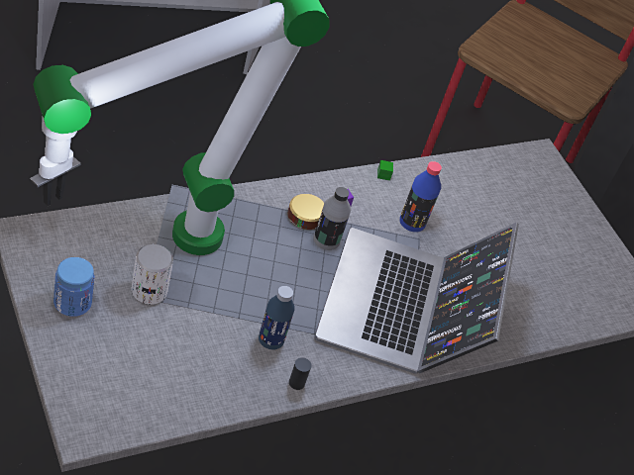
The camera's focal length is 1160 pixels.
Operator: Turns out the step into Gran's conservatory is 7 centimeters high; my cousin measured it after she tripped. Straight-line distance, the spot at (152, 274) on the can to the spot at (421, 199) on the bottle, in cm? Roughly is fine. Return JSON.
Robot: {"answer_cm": 65}
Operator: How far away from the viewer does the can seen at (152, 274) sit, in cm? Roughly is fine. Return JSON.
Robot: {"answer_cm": 228}
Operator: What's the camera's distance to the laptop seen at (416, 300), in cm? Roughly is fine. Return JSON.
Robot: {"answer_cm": 250}
